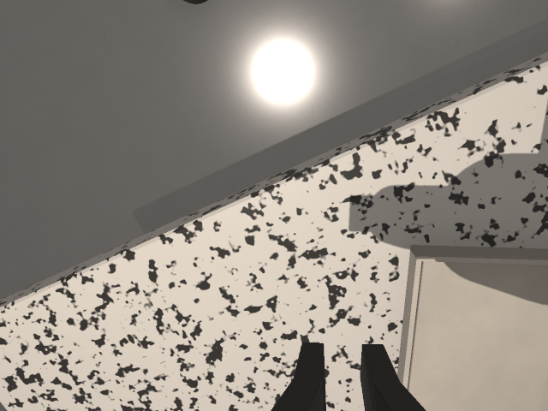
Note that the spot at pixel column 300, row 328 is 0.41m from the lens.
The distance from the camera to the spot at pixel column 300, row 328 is 0.41m.
